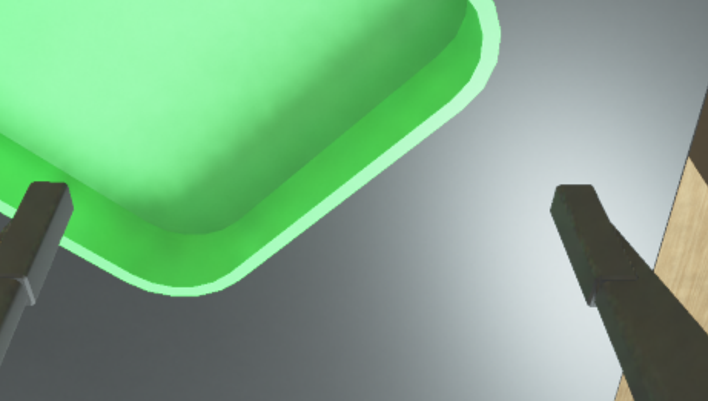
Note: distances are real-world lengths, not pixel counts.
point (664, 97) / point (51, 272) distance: 11.7 inches.
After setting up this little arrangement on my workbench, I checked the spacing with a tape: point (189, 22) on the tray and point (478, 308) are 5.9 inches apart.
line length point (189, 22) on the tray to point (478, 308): 5.9 inches.
